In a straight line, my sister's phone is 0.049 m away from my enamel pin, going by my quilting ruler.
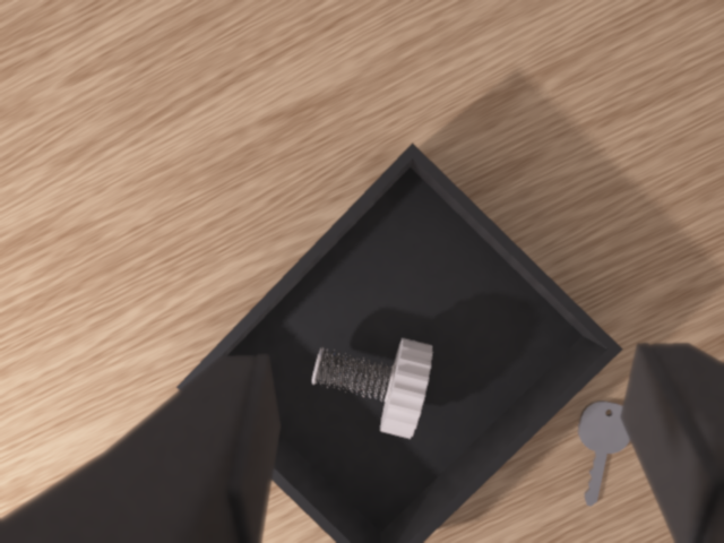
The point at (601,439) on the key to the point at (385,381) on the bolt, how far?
~0.126 m
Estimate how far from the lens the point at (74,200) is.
The depth is 0.364 m.
